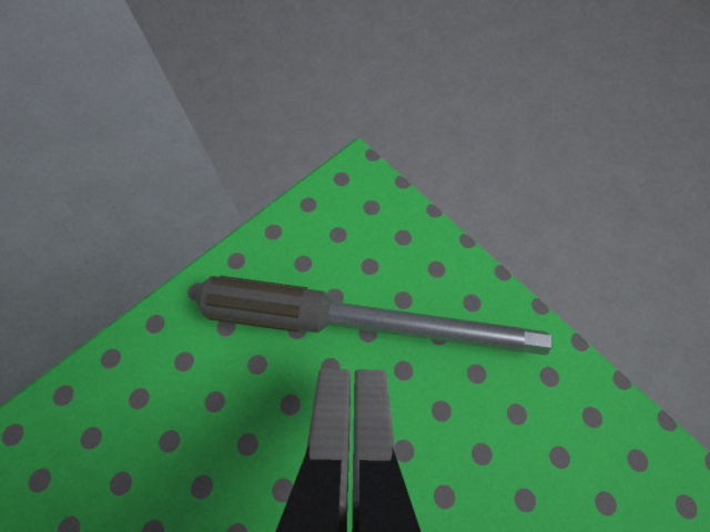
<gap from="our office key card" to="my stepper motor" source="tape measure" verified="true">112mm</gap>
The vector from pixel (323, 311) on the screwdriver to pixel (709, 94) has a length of 1685mm.
